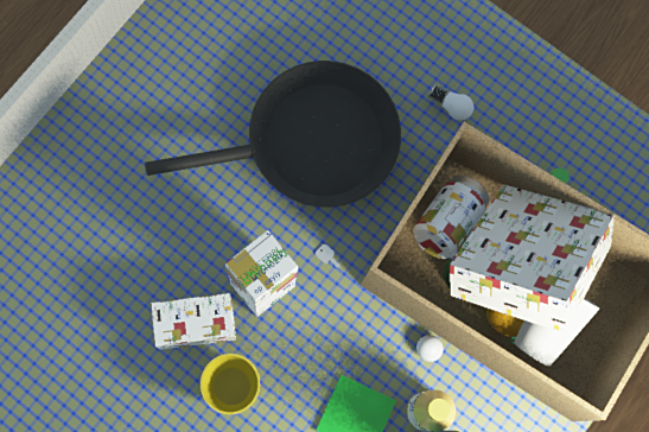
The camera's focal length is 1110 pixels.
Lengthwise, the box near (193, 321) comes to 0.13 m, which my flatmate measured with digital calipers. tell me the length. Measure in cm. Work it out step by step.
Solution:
True size ≈ 13.0 cm (as stated)
Answer: 13.0 cm
